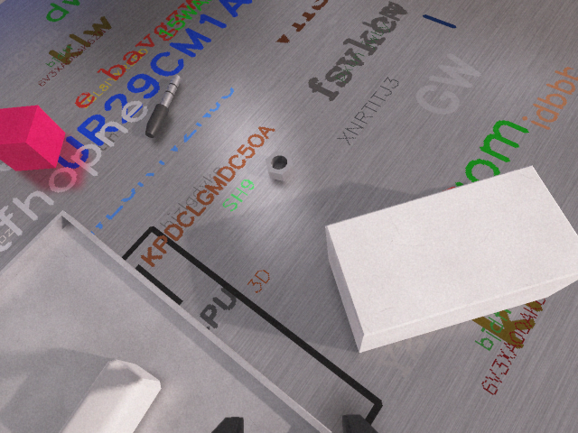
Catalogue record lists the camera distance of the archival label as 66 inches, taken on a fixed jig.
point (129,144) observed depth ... 11.4 inches
